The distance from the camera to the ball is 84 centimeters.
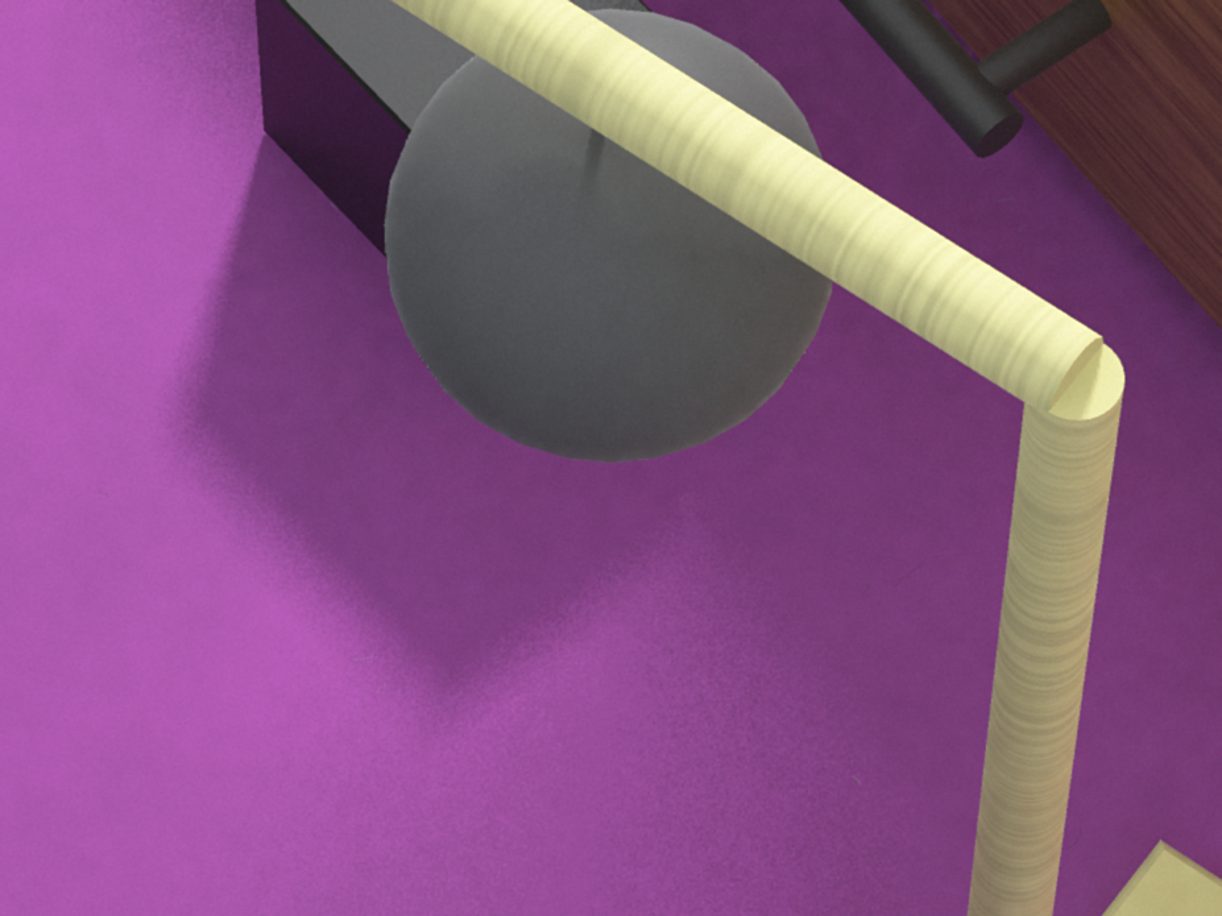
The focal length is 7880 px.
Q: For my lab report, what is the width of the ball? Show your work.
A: Distance from the camera ≈ 84.0 cm (given)
Edge pixels: (390, 182), (752, 412)
Size in pixels = √((752 − 390)² + (412 − 182)²) = 429 px
True size = distance from the camera × size in pixels ÷ focal length = 84.0 × 429 ÷ 7880 = 4.6 cm
